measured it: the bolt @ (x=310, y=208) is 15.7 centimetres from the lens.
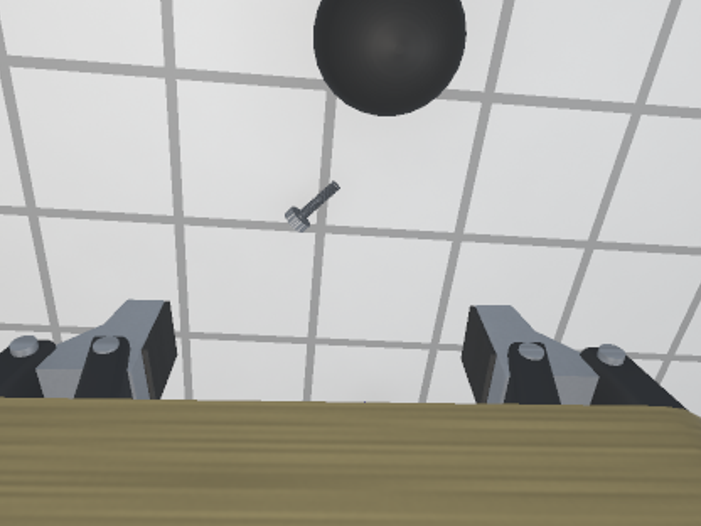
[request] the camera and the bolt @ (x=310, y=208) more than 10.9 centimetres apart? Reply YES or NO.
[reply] YES
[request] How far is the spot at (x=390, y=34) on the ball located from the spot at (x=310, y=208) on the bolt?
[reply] Approx. 6.1 centimetres
